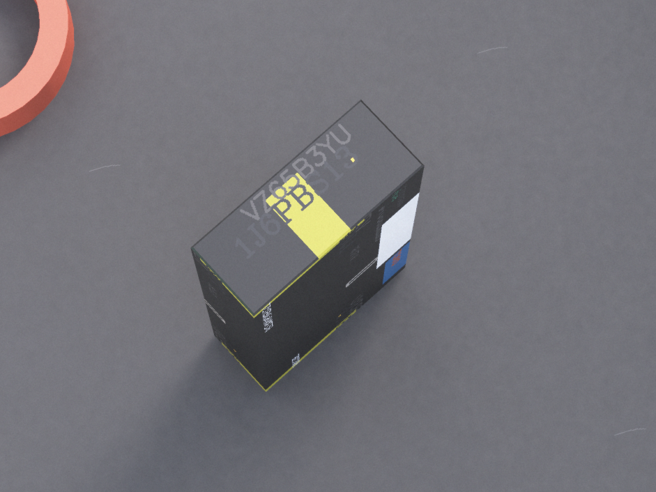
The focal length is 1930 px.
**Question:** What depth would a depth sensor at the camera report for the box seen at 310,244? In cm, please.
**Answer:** 74.4

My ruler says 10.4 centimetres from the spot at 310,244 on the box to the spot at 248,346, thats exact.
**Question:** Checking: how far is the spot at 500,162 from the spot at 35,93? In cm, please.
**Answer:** 24.2

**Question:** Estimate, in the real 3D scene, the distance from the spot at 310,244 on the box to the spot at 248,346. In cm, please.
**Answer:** 10.4

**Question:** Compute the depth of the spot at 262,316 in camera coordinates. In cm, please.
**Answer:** 80.5

